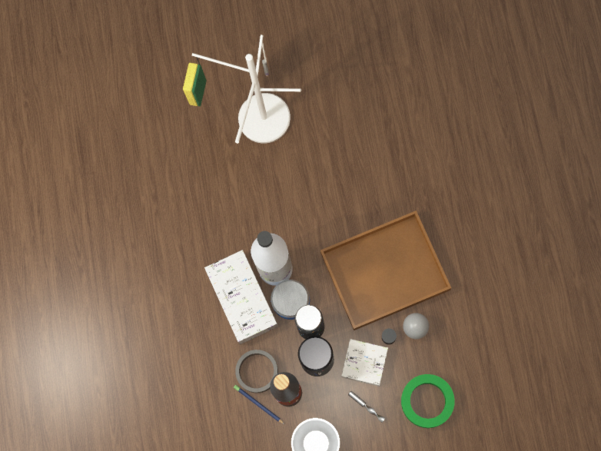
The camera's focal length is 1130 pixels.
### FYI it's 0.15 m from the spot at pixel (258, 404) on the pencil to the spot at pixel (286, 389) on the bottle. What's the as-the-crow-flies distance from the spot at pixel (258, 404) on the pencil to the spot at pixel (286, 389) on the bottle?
0.15 m, going by the figure you gave.

